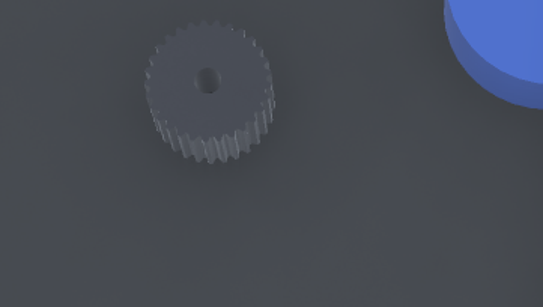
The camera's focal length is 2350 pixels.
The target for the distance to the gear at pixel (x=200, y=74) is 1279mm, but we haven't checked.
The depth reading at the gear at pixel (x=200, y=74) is 650mm.
